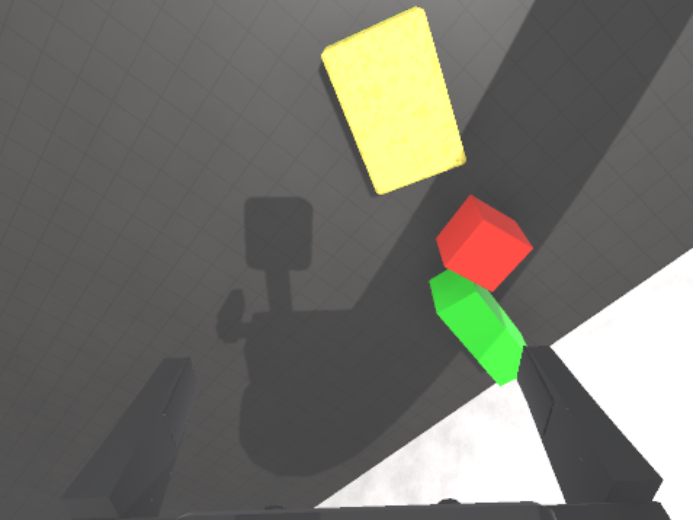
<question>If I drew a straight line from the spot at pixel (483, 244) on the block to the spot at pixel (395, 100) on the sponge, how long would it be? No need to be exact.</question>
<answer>Straight line: 12 cm.</answer>
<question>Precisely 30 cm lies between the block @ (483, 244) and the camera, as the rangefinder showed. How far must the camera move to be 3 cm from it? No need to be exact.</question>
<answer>Going by the figure you gave, it's 27 cm.</answer>
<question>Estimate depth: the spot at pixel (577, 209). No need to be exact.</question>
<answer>33 cm from the camera.</answer>
